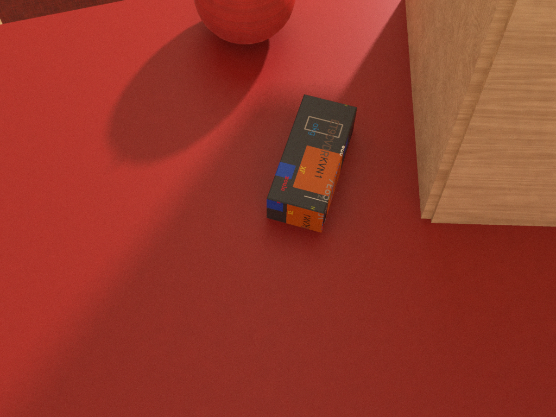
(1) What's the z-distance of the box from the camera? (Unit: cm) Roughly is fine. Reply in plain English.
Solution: Estimated at 55 cm.
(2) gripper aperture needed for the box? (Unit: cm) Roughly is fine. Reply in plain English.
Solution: I'd say 4 cm.
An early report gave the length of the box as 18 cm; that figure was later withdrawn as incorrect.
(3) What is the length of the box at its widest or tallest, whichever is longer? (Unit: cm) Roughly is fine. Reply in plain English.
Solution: Roughly 10 cm at its longest.
